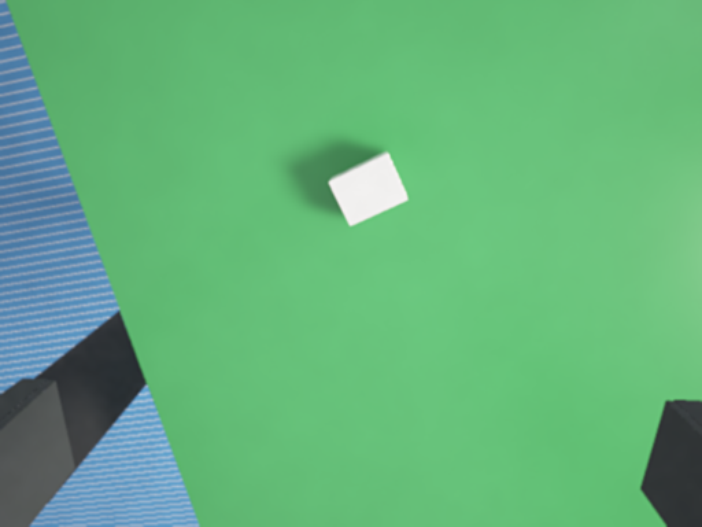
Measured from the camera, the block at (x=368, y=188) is 29.2 cm away.
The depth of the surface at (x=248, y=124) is 30.2 cm.
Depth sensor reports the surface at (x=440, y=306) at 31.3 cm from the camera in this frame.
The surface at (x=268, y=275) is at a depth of 31.2 cm.
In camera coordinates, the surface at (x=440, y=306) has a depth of 31.3 cm.
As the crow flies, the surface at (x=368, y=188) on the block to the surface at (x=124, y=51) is 16.4 cm.
